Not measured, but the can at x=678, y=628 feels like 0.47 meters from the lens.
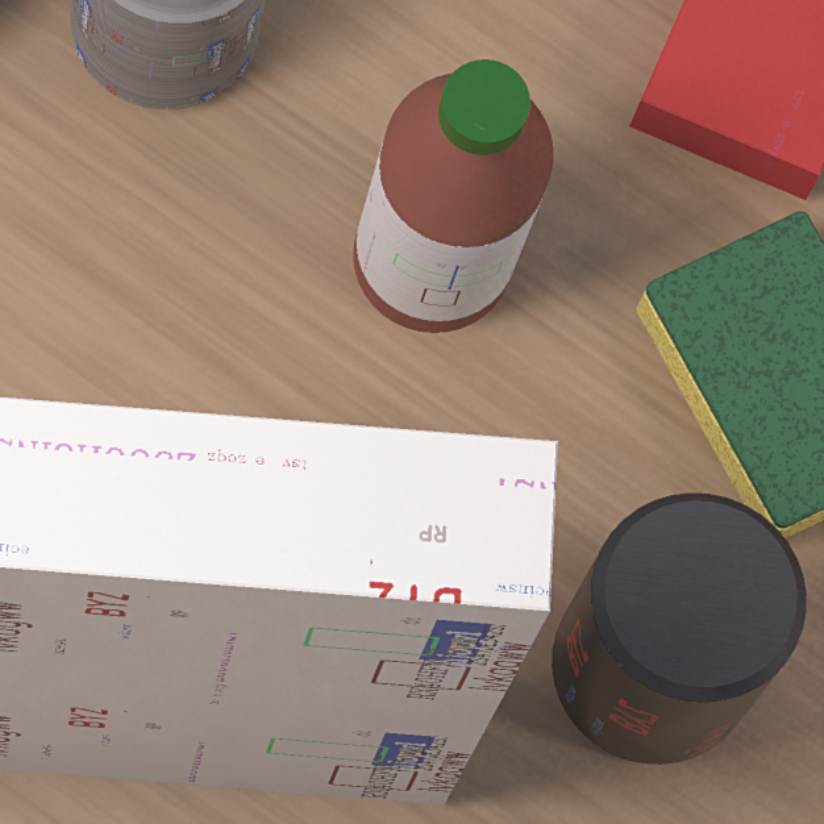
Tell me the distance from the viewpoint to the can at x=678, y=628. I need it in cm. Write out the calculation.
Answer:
Real size ≈ 7.2 cm
Edge pixels: (587, 572), (768, 685)
Apparent size = √((768 − 587)² + (685 − 572)²) = 213 px
Focal length ≈ 4650 px
Distance = focal length × real size / apparent size = 4650 × 7.2 / 213 = 157.2 cm
